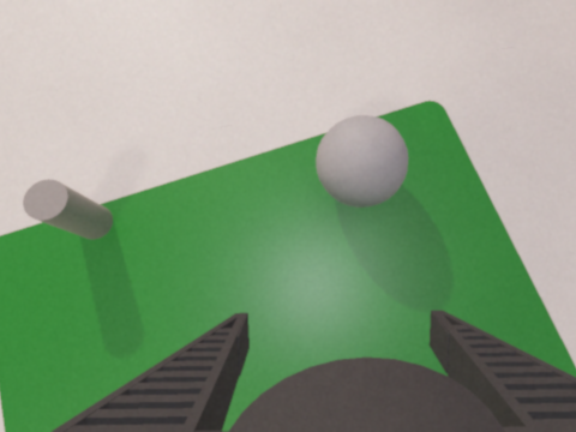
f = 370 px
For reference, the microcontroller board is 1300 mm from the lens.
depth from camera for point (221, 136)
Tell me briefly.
Its depth is about 269 mm.
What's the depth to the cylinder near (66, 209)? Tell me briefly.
Depth: 208 mm.
